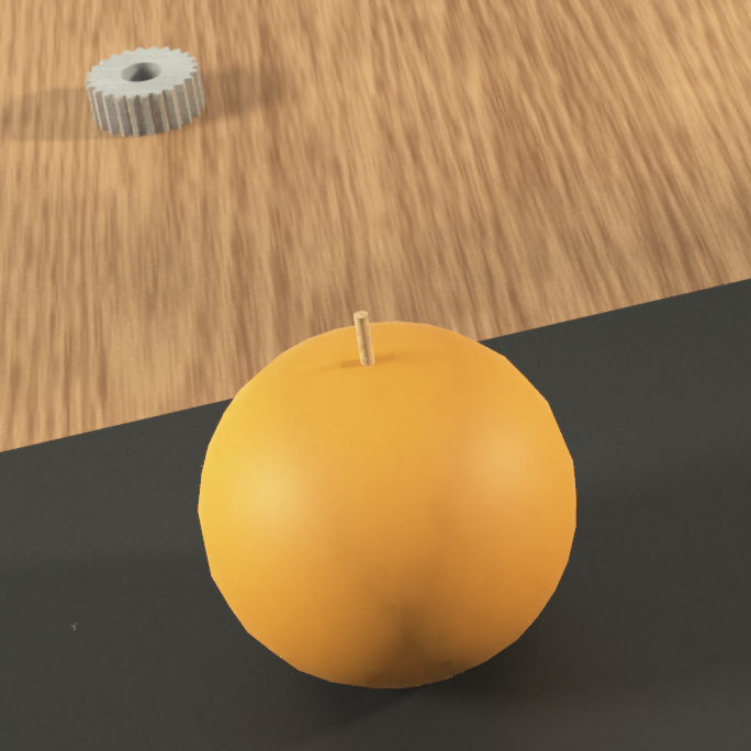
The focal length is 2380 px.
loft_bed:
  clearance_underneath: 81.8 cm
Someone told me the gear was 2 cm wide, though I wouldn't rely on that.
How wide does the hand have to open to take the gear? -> ~2.9 cm.
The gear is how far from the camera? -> ~63.3 cm.
